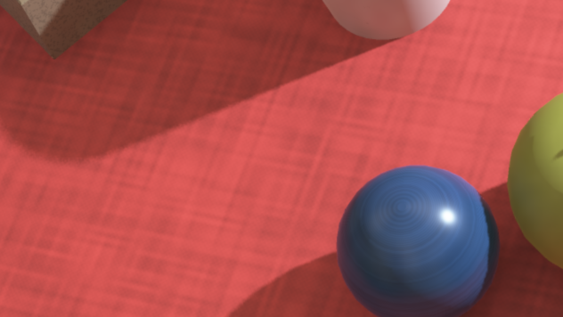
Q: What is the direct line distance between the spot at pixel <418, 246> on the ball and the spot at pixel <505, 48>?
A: 15 cm
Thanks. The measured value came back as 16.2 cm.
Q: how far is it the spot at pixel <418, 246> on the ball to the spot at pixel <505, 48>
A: 16.2 cm
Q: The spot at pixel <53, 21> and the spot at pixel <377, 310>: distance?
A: 25.7 cm
